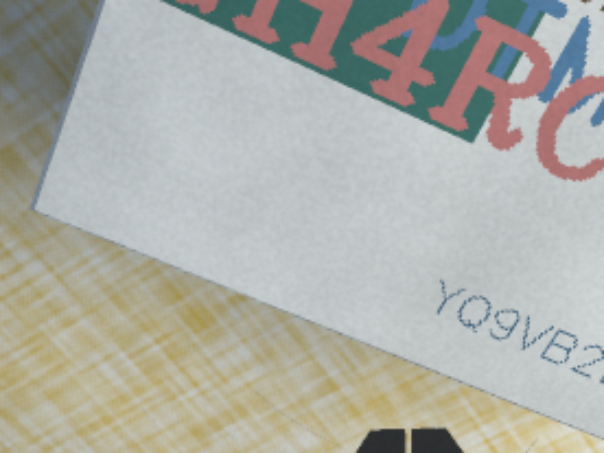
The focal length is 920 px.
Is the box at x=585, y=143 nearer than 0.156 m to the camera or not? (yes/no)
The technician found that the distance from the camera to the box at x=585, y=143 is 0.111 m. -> yes
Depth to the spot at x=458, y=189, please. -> ~0.115 m
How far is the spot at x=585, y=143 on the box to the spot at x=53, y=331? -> ~0.123 m
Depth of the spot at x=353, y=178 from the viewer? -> ~0.116 m
